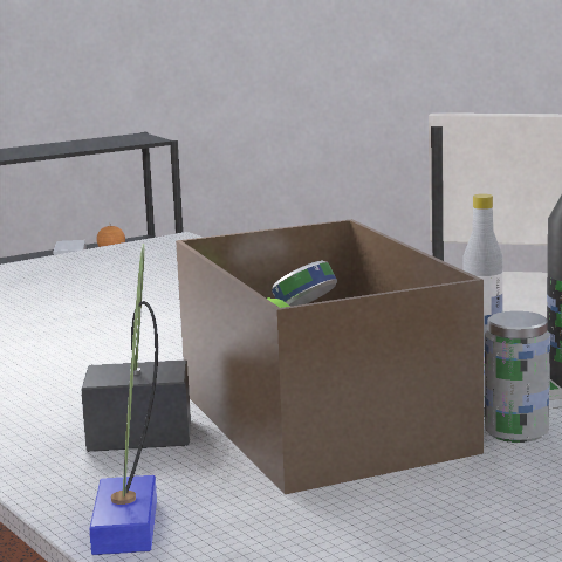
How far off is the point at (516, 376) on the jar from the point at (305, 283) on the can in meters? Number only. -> 0.31
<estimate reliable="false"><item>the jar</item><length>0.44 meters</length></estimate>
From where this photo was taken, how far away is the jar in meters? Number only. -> 1.65
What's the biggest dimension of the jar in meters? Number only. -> 0.16
